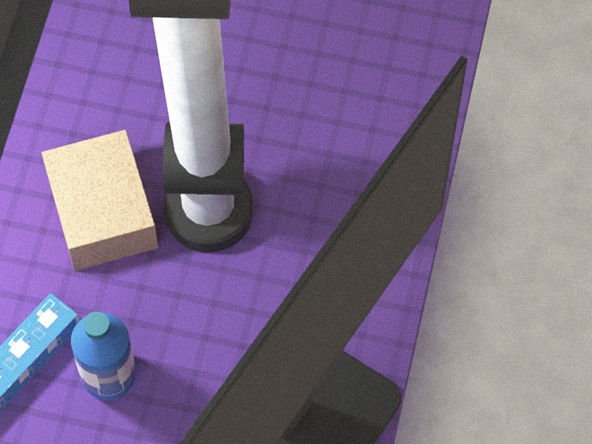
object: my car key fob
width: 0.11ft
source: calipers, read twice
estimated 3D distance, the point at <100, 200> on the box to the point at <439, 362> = 3.4ft
